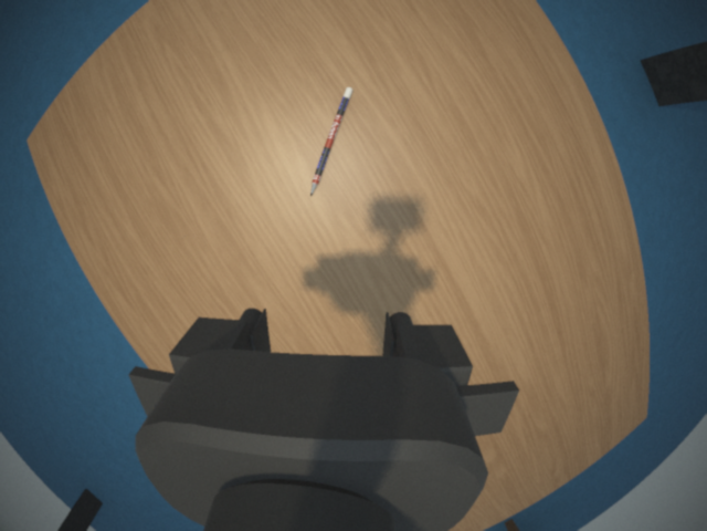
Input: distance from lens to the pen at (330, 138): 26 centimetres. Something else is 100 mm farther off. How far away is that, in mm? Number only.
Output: 360
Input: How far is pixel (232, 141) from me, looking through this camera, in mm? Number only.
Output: 262
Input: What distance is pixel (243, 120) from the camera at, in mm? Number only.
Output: 257
